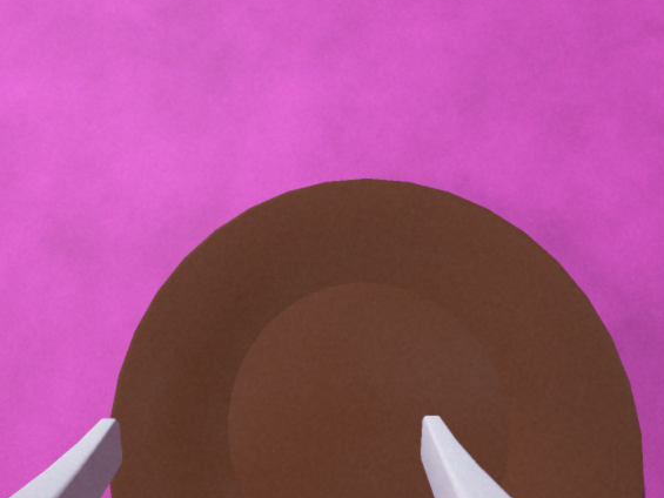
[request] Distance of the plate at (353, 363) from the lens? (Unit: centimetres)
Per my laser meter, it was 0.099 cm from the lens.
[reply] It looks closer to 23 cm, so I'd double-check that 0.099 cm.
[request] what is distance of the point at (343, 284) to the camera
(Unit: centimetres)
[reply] 24 cm.
